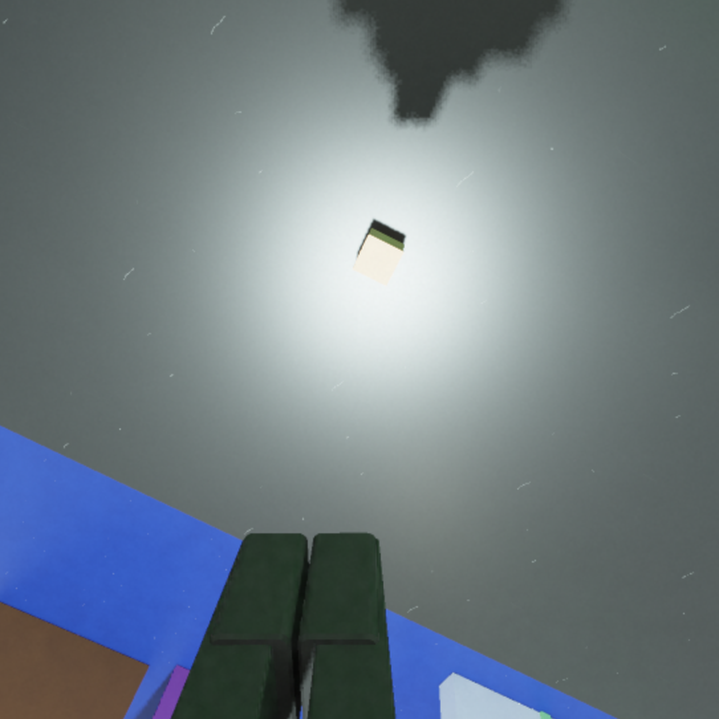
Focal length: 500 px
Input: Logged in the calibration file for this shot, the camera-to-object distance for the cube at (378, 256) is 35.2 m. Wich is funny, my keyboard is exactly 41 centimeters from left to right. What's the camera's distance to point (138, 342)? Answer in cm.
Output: Roughly 42.9 centimeters.
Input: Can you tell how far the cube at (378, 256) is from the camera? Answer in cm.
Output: I think there's been a mix-up: it looks like 35.2 centimeters, not 35.2 m.
